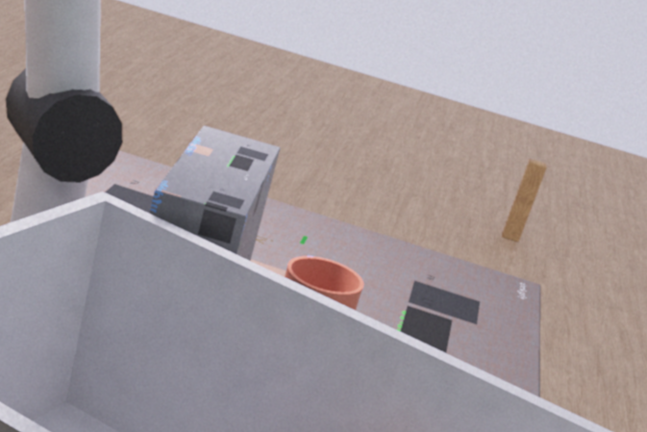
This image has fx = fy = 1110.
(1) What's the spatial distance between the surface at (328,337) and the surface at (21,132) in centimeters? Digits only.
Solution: 35
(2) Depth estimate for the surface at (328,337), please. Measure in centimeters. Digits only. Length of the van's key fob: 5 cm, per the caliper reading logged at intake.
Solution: 70
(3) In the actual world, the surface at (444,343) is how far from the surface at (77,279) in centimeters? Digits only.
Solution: 44
